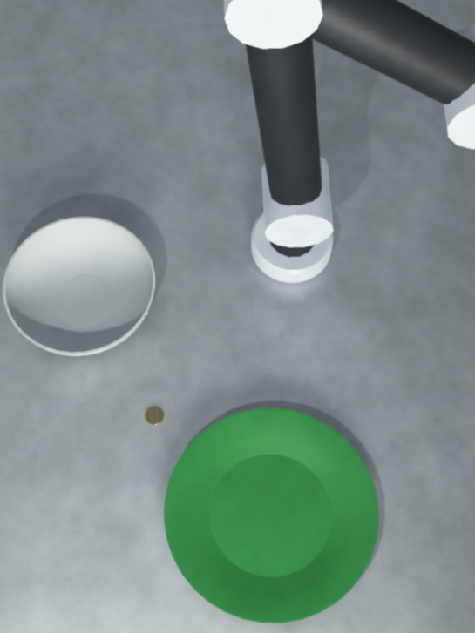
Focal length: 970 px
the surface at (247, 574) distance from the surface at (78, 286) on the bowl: 17.6 in
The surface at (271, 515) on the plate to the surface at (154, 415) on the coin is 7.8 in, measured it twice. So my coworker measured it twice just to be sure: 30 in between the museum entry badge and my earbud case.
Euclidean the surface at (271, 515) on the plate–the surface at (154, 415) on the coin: 7.8 in
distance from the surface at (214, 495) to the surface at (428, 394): 12.2 in
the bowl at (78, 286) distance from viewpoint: 52.3 in
